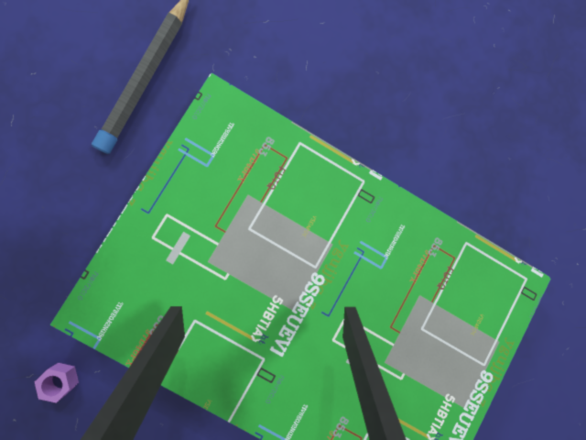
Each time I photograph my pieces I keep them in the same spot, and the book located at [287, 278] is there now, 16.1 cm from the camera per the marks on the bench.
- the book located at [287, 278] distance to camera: 16.1 cm
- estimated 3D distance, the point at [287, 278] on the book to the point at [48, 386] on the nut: 14.7 cm
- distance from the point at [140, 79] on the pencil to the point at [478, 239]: 21.5 cm
